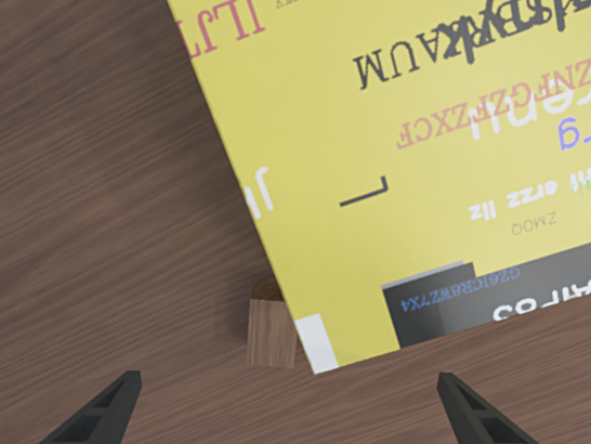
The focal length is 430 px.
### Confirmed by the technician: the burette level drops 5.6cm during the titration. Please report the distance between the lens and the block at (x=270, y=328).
20cm.

